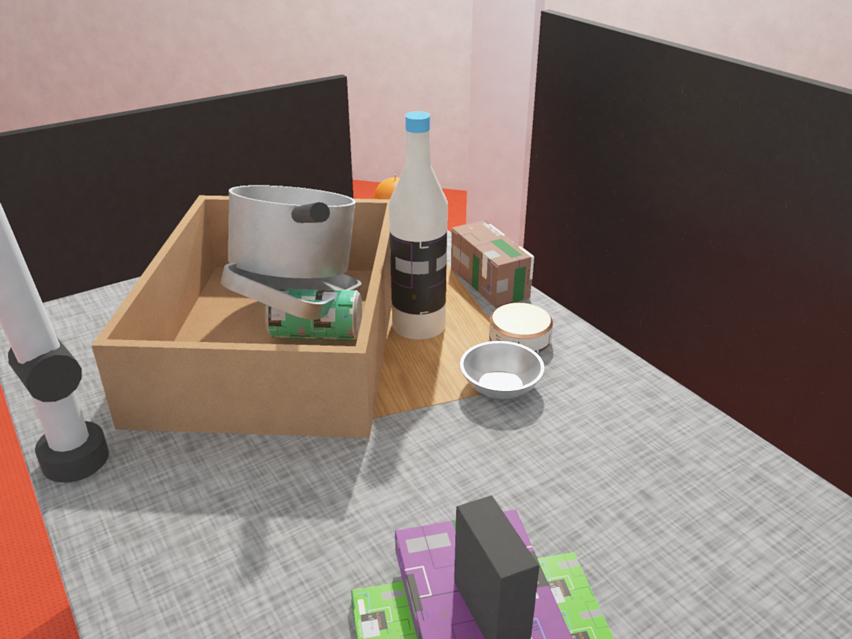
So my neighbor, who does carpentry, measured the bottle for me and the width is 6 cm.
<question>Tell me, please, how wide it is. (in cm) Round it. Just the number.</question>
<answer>6</answer>
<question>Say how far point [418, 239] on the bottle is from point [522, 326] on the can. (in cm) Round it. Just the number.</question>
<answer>15</answer>
